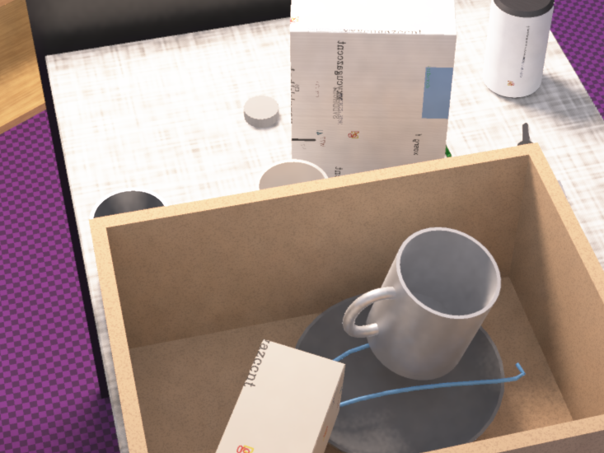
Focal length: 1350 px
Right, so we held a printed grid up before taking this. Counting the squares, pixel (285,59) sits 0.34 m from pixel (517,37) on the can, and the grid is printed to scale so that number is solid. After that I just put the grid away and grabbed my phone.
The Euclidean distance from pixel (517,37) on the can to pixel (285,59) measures 0.34 m.
